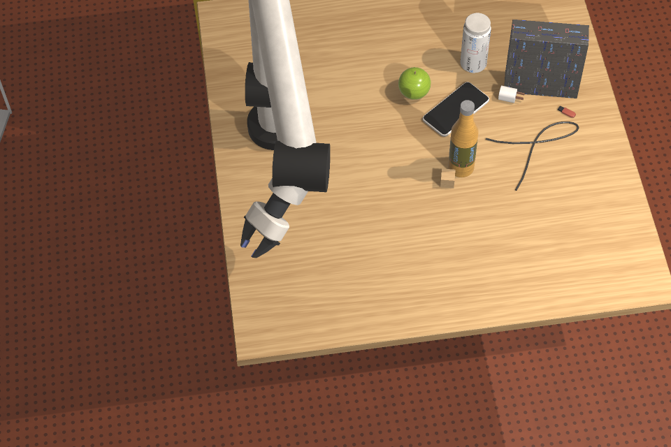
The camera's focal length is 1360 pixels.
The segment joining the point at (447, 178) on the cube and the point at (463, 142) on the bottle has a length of 0.11 metres.
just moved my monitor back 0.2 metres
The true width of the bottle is 0.06 metres.
